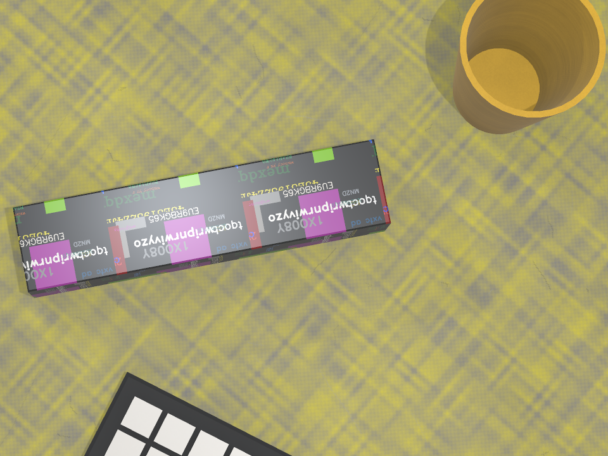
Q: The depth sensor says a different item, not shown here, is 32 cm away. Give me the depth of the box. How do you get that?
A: Physical size ≈ 18.6 cm
Edges: (21, 253), (382, 184)
Size in pixels = √((382 − 21)² + (253 − 184)²) = 368 px
Focal length ≈ 1980 px
Depth = focal length × physical size / size in pixels = 1980 × 18.6 / 368 = 100.1 cm
